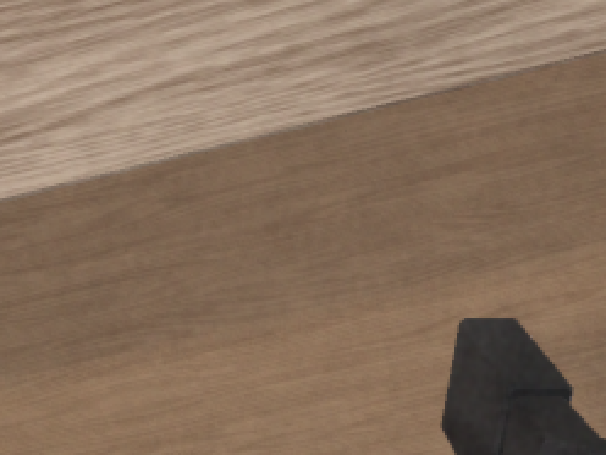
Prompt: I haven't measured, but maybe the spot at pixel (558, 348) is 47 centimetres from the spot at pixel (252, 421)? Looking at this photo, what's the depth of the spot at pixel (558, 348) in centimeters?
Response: 142.9 centimetres

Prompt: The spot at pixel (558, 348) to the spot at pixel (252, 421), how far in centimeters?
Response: 52.2 centimetres

